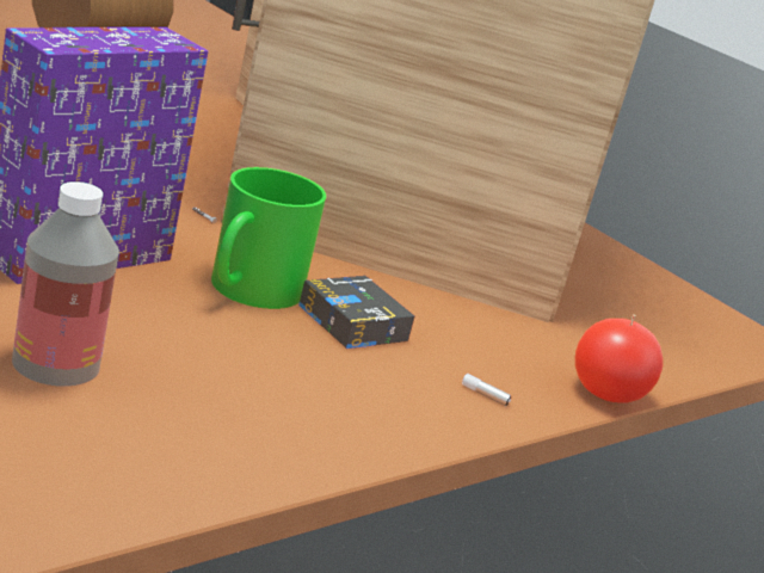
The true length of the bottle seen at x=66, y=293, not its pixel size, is 15 cm.
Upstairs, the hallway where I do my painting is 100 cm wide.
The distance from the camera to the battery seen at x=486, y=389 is 114 cm.
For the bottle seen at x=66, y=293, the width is 6 cm.
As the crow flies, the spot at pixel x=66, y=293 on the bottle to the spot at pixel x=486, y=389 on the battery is 37 cm.
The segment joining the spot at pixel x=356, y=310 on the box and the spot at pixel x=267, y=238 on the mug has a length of 10 cm.
